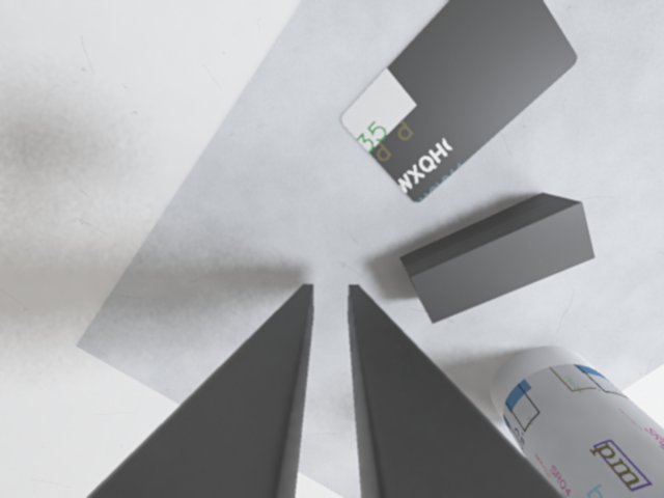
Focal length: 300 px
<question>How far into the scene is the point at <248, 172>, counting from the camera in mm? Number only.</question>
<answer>139</answer>
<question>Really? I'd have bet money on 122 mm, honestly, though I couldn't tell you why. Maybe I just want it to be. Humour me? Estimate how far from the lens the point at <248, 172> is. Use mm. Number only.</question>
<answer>139</answer>
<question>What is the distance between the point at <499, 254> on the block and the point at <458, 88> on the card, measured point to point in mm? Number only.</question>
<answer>73</answer>
